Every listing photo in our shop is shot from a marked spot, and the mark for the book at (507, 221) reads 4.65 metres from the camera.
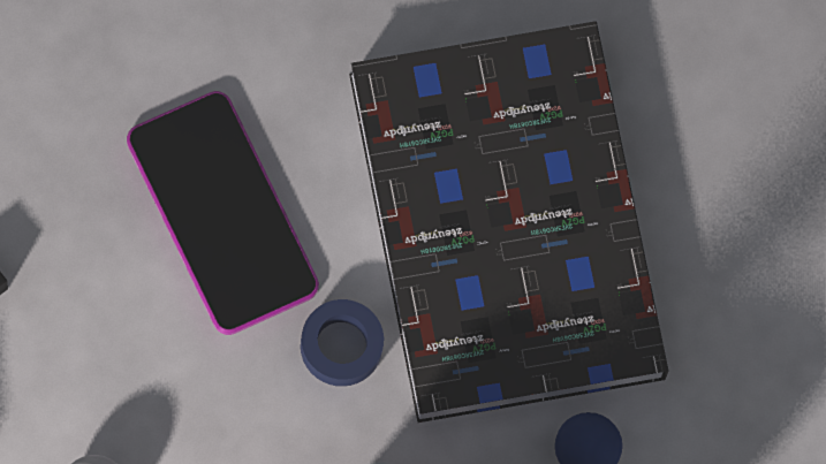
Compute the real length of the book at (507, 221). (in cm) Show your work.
Distance ≈ 465.0 cm (from the question)
Edge pixels: (473, 42), (543, 400)
Size in pixels = √((543 − 473)² + (400 − 42)²) = 365 px
Focal length ≈ 6210 px
Physical size = distance × size in pixels ÷ focal length = 465.0 × 365 ÷ 6210 = 27.3 cm
